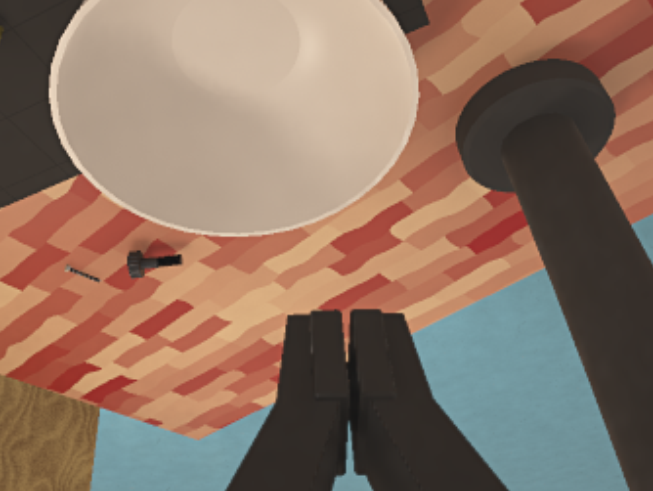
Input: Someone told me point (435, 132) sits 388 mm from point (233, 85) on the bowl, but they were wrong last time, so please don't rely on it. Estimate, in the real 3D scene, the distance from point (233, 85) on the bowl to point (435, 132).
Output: 129 mm or so.
